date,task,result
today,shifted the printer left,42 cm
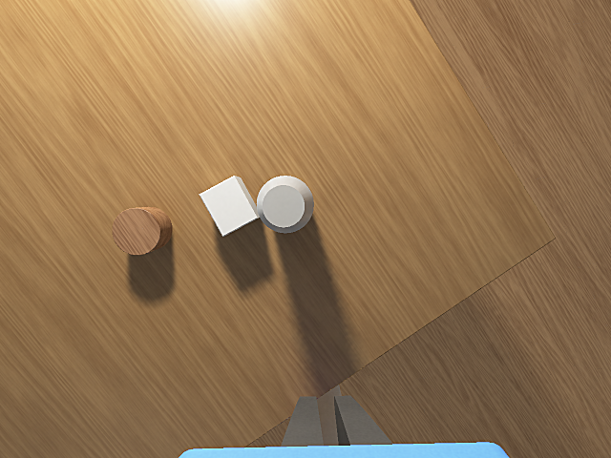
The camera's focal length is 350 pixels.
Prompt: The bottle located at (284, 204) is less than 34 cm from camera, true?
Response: Yes.

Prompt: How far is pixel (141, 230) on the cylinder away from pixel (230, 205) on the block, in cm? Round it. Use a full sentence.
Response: The Euclidean distance from pixel (141, 230) on the cylinder to pixel (230, 205) on the block measures 10 cm.

